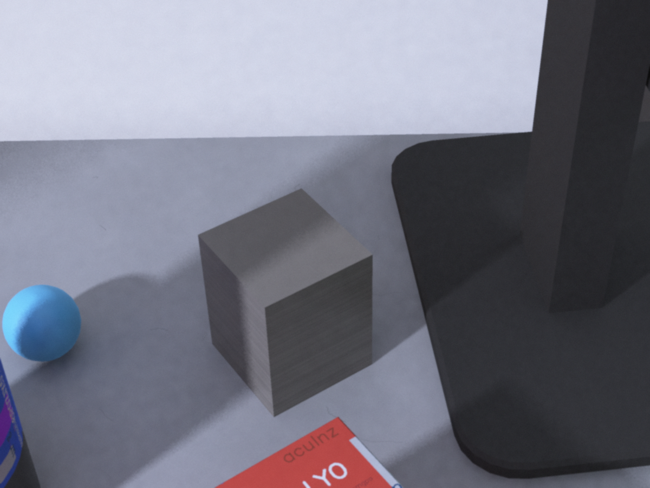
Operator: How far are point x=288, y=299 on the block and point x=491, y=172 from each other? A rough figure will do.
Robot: About 0.19 m.
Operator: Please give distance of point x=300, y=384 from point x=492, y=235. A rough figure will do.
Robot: About 0.13 m.
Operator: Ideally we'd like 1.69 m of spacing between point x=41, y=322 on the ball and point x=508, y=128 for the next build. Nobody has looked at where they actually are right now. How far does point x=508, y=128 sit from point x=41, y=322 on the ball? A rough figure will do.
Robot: About 1.79 m.
